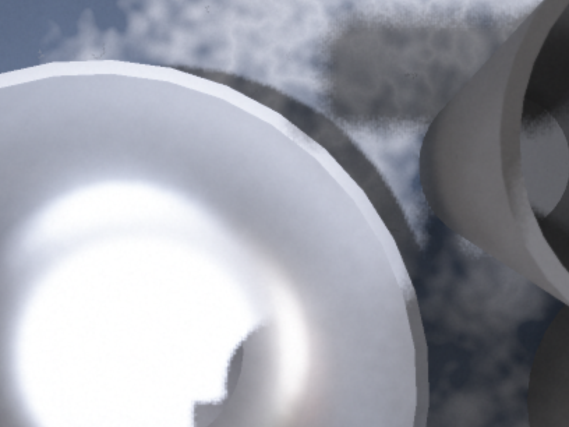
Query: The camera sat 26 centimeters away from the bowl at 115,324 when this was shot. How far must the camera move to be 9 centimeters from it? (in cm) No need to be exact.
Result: 17
